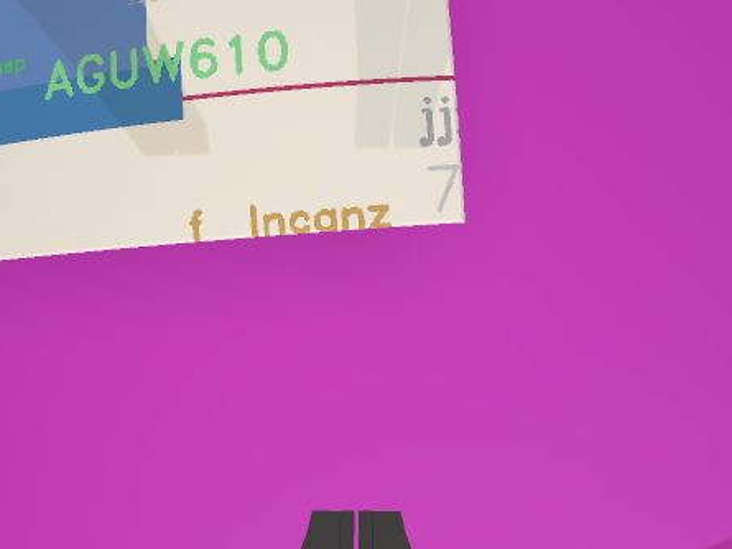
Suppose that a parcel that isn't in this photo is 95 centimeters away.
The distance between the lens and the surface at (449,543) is 26 centimeters.
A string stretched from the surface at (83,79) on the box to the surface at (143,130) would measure 2 centimeters.
